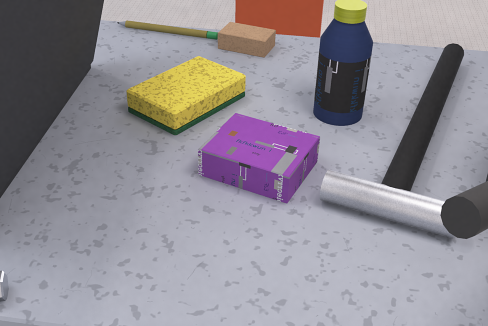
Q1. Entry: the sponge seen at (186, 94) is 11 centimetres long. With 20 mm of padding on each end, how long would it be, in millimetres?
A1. 150 mm.

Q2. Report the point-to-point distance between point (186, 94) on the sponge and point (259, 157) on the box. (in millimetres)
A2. Approximately 124 mm.

